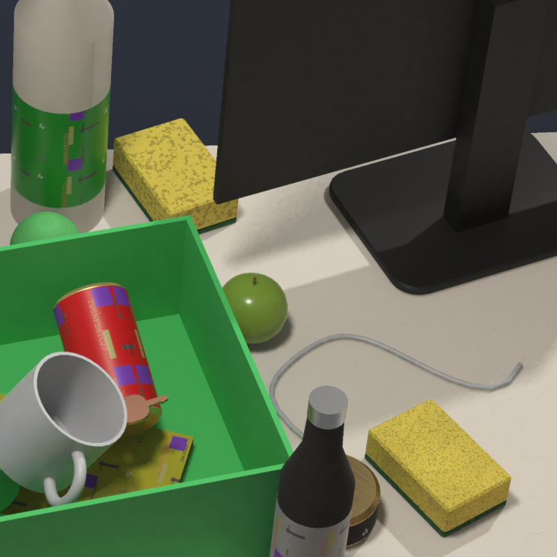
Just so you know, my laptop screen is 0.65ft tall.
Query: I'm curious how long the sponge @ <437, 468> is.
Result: ~0.4ft
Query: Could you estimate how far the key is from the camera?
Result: ~7.7ft
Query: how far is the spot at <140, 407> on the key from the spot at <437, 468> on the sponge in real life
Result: ~0.8ft
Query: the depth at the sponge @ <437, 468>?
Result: ~7.8ft
